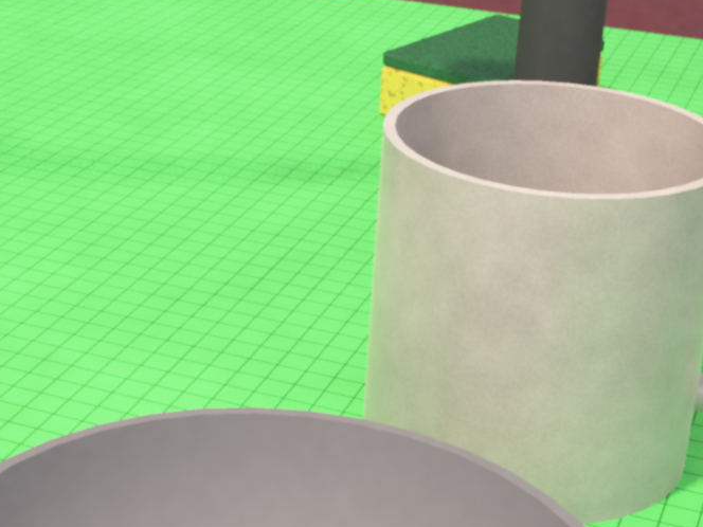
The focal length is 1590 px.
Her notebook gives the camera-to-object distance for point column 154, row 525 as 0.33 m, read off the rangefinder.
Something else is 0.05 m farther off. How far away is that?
0.38 m
